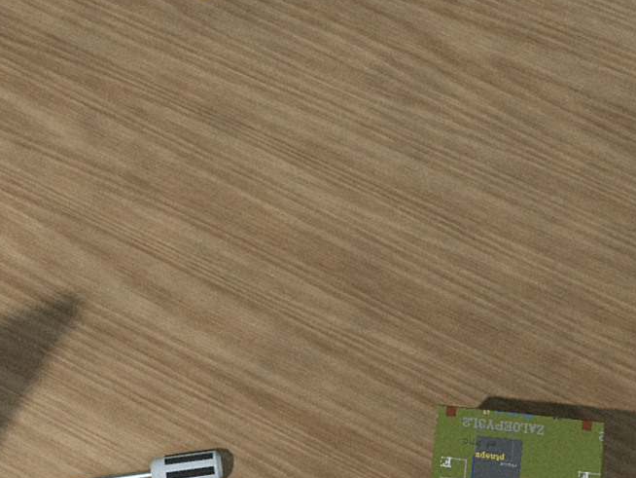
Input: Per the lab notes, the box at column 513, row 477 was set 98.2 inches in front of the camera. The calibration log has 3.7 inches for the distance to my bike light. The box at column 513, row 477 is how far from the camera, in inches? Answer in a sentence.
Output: That's given as 98.2 inches.
